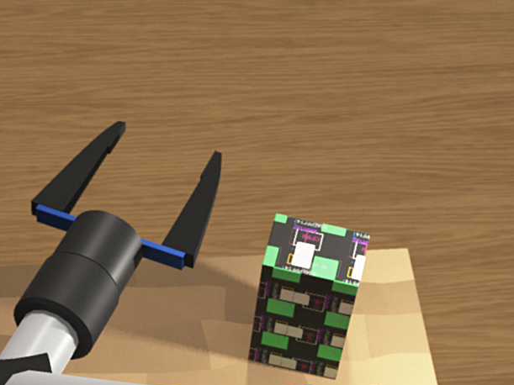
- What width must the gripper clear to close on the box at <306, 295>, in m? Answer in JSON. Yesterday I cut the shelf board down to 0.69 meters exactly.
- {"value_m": 0.09}
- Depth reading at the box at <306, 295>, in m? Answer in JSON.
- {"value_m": 1.38}
